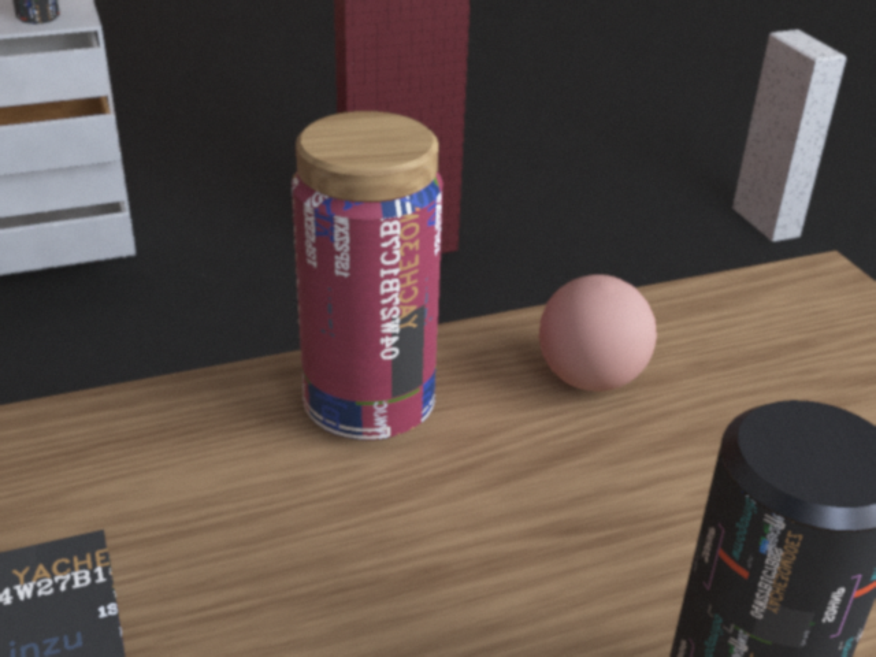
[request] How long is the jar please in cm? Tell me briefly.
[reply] Roughly 14.7 centimetres at its longest.
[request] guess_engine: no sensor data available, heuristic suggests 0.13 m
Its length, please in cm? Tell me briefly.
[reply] About 14.7 centimetres, I think.
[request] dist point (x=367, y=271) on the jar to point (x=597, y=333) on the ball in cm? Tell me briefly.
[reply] approx 12.1 centimetres
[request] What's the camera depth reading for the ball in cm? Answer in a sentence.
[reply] Its depth is about 49.9 centimetres.
